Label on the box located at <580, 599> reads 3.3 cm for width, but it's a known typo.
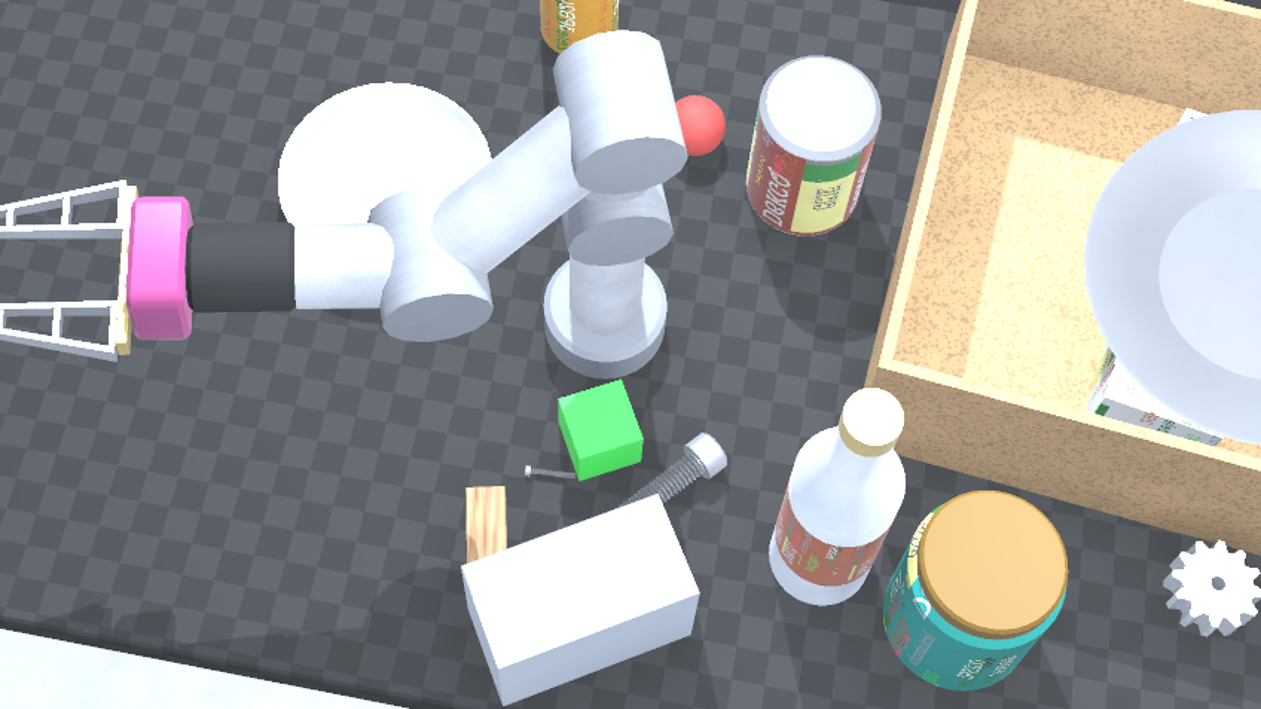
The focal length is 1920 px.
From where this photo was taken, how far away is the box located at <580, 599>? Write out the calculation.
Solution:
Physical size ≈ 12.0 cm
Opposite edges: (479, 637), (685, 560)
Size in pixels = √((685 − 479)² + (637 − 560)²) = 220 px
Depth = focal length × physical size ÷ size in pixels = 1920 × 12.0 ÷ 220 = 104.7 cm
